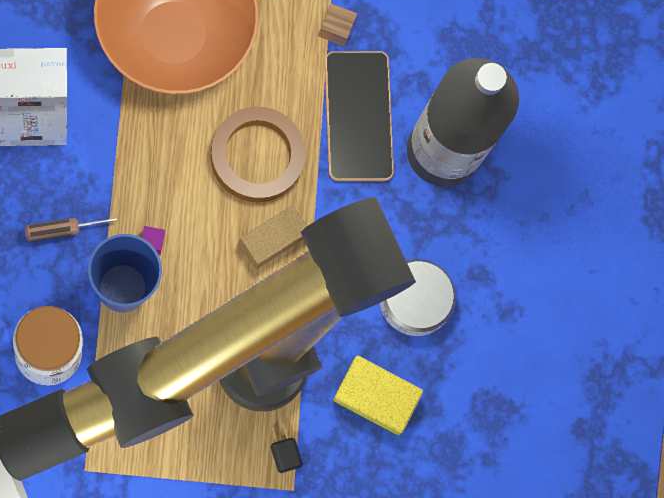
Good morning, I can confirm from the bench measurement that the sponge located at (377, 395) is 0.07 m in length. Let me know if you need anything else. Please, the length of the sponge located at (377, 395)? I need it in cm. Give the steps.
Physical span = 7.0 cm (as stated)
So the length is 7.0 cm.
